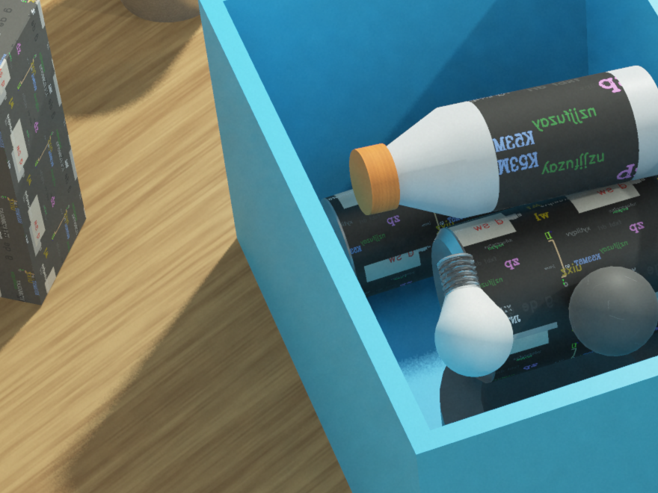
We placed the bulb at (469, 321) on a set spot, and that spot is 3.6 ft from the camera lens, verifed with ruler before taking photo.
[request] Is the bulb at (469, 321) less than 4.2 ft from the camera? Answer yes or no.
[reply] yes
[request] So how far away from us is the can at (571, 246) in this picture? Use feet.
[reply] 3.7
